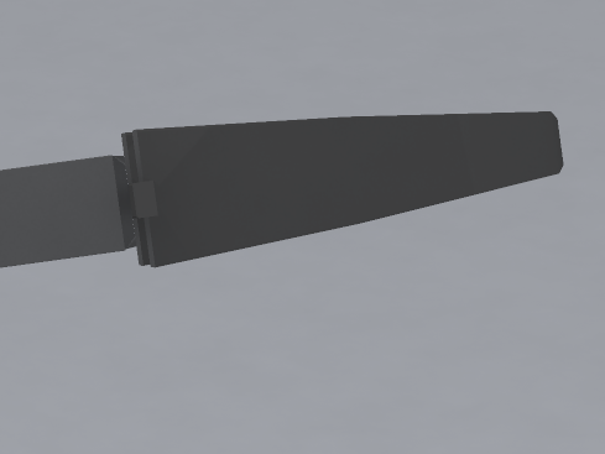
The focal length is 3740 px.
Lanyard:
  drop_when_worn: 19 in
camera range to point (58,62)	164 in
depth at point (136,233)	41 in
